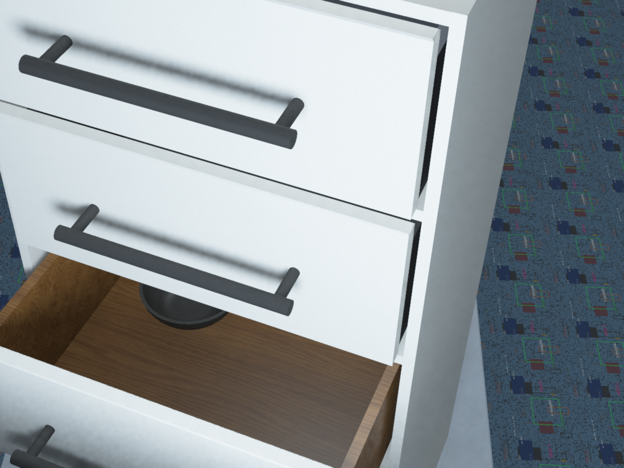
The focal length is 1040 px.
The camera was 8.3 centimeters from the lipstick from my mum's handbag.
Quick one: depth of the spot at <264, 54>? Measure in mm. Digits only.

565

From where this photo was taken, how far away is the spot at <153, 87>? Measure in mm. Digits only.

614

